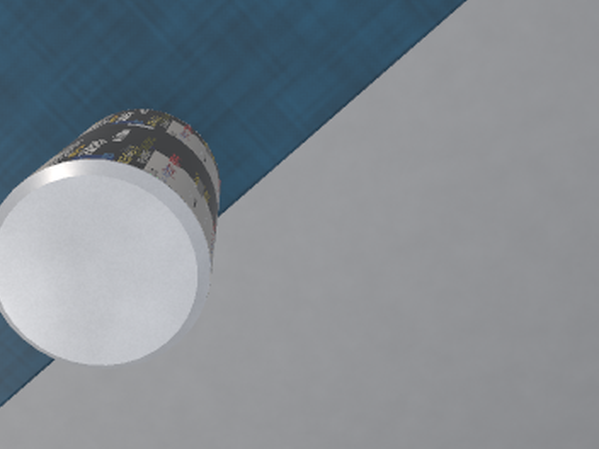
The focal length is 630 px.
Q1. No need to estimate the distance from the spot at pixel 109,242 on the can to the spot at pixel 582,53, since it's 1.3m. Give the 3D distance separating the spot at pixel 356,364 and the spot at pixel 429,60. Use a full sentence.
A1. Taking depth into account, the spot at pixel 356,364 and the spot at pixel 429,60 are 0.69m apart.

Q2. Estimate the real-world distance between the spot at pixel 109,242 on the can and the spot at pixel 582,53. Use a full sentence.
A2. The distance from the spot at pixel 109,242 on the can to the spot at pixel 582,53 is 1.3m.

